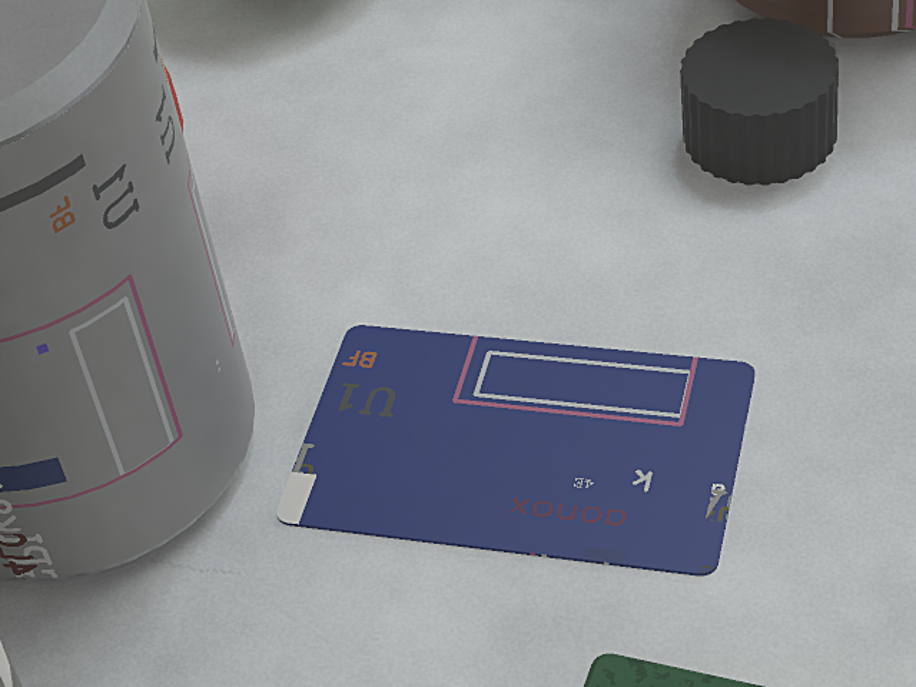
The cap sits 43cm from the camera.
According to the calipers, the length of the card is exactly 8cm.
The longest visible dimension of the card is 8cm.
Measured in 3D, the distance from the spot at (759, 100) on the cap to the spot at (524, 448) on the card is 9cm.
